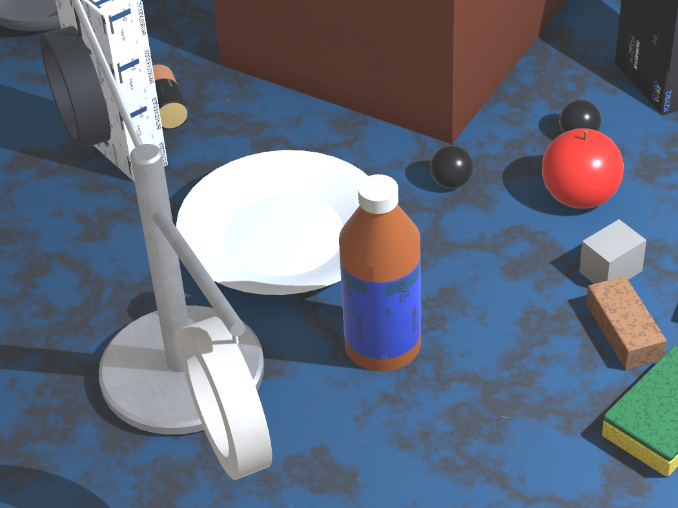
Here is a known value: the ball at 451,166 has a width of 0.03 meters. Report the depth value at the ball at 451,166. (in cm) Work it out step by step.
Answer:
Real size ~ 3.0 cm (your figure)
Opposite edges: (430, 167), (473, 167)
Apparent size = 473 - 430 = 43 px
Focal length ~ 1540 px
Depth = focal length * real size / apparent size = 1540 * 3.0 / 43 = 107.4 cm
